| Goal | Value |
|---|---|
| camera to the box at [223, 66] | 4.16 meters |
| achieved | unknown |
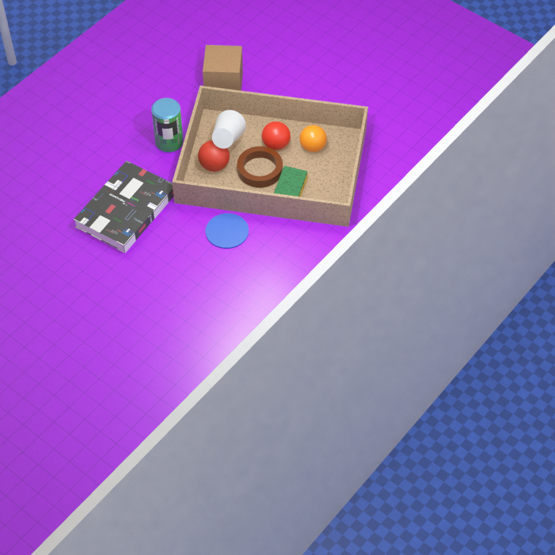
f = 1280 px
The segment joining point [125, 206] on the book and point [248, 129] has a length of 0.37 meters.
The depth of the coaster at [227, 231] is 2.86 meters.
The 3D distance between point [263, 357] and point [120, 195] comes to 0.8 meters.
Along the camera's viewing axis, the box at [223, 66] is 3.04 meters out.
